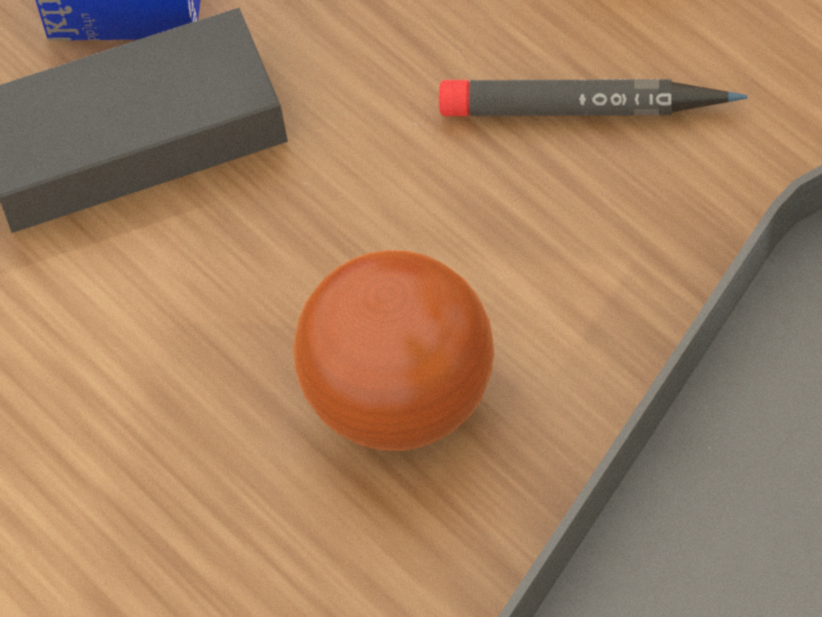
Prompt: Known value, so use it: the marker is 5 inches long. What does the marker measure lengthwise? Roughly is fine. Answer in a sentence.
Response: You said it's 5 inches.

